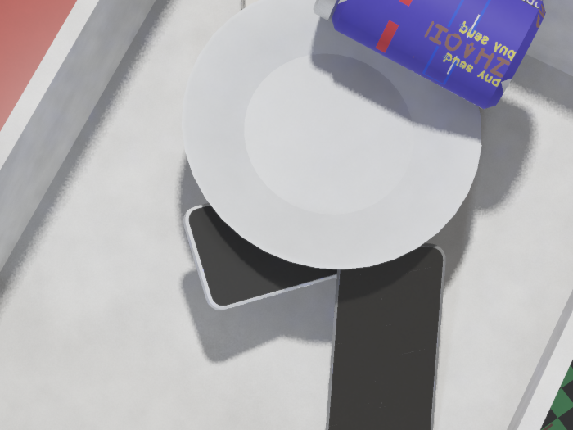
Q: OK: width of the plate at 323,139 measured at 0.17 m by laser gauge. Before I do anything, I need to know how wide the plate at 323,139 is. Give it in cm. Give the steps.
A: Actual size ≈ 17.0 cm (your figure)
There's nothing to calculate: the width is 17.0 cm.
